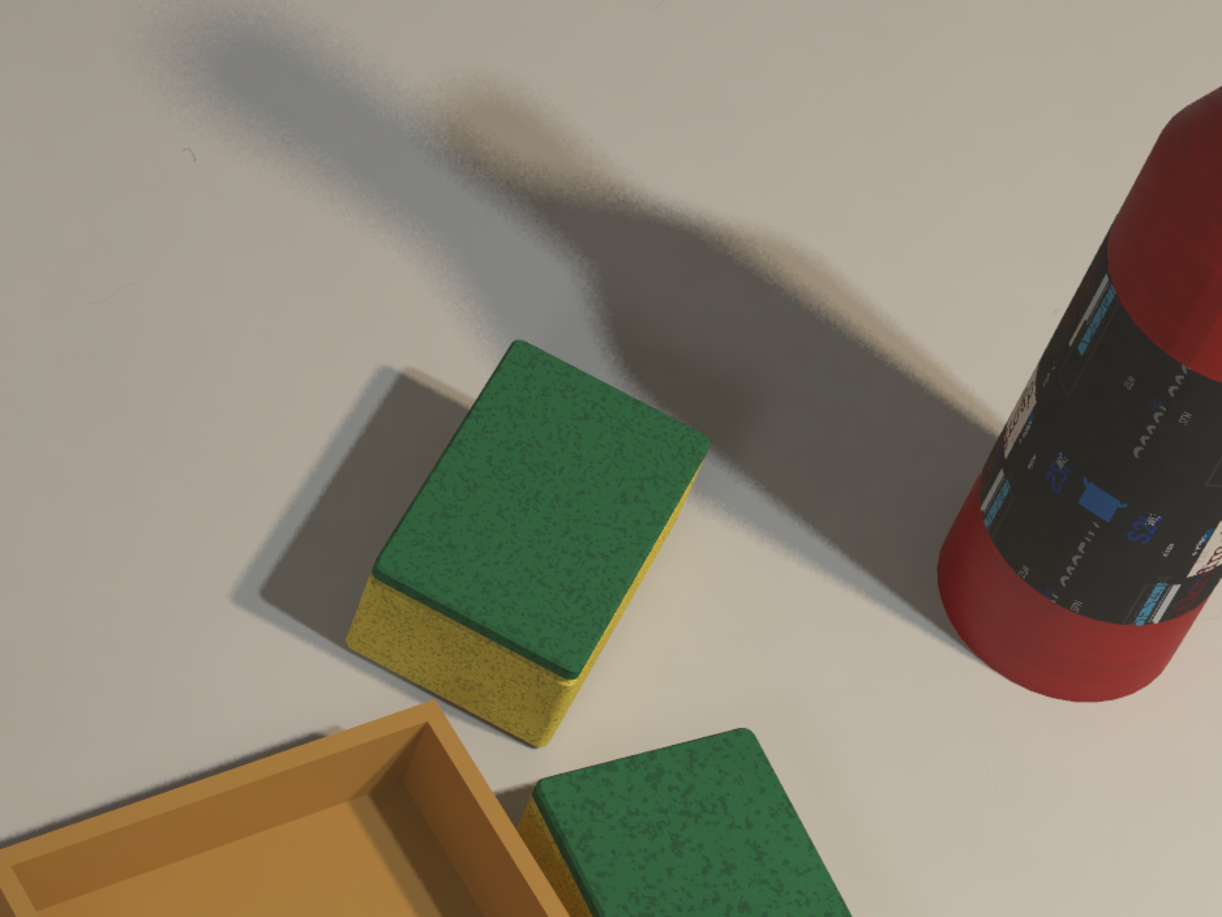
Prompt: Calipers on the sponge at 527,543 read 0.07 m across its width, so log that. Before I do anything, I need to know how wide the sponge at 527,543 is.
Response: Edge to edge, the sponge at 527,543 spans 0.07 m.

